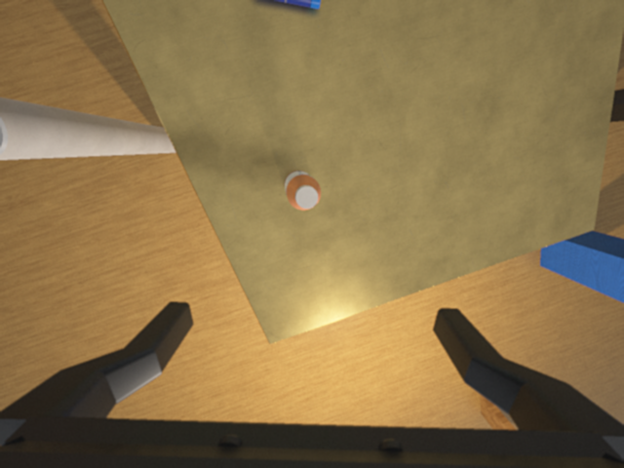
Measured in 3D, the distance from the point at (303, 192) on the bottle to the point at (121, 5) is 35.1cm.
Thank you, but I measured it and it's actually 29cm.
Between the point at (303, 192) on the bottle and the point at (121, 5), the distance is 29cm.
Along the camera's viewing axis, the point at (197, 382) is 122.7cm out.
